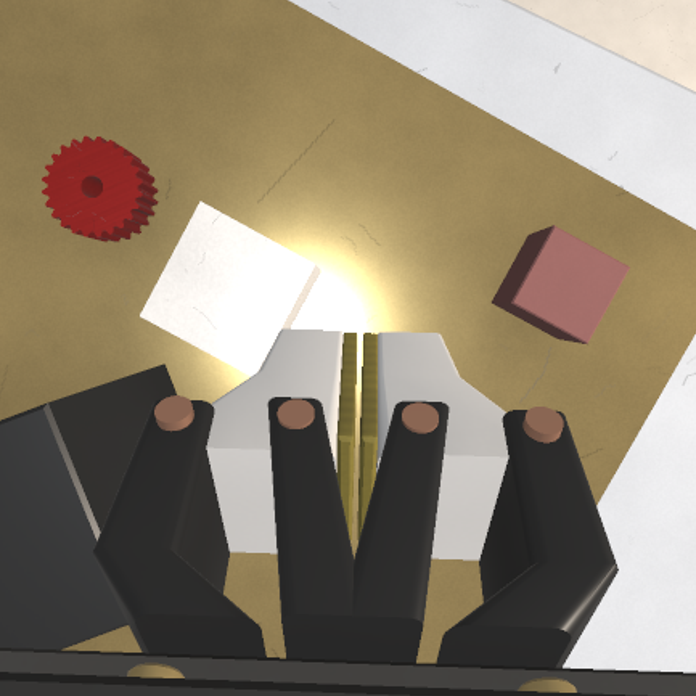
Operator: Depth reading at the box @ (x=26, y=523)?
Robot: 11.4 cm.
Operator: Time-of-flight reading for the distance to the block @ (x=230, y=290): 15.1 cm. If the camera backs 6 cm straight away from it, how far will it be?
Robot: 21.1 cm.
